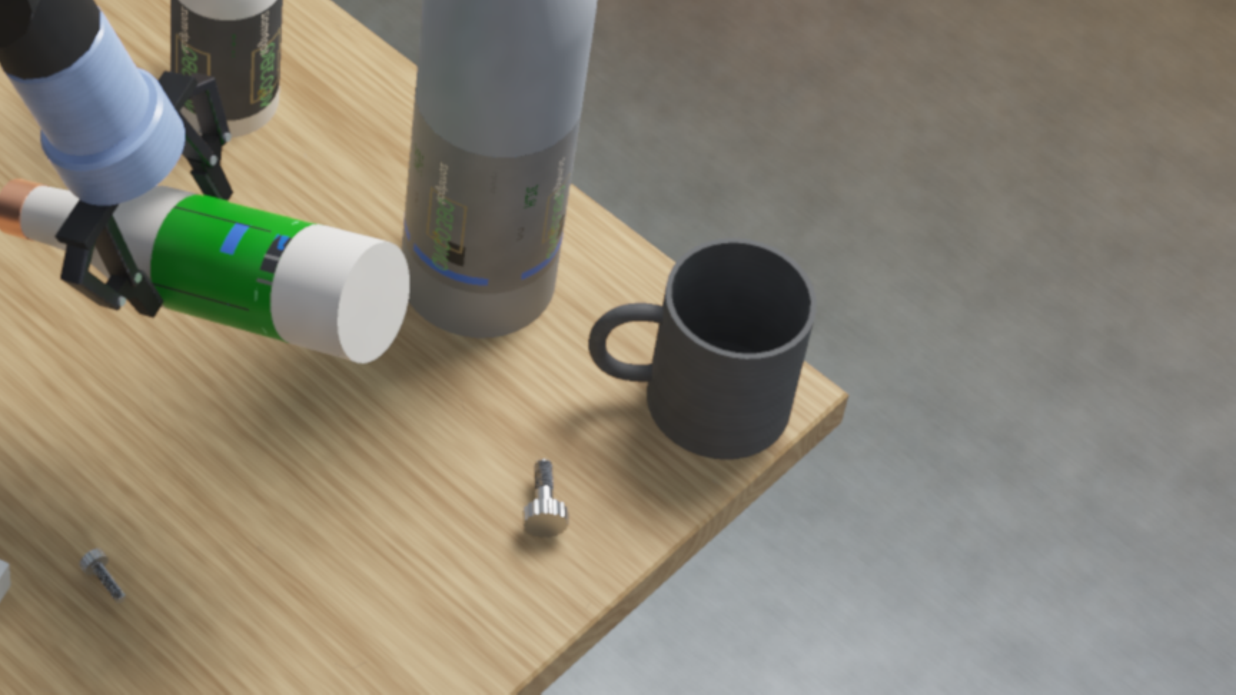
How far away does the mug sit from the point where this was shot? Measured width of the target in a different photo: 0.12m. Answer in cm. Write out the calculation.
Physical size ≈ 11.3 cm
Edges: (652, 415), (799, 267)
Apparent size = sqrt((799 - 652)^2 + (415 - 267)^2) = 209 px
Focal length ≈ 3220 px
Depth = focal length * physical size / apparent size = 3220 * 11.3 / 209 = 174.1 cm
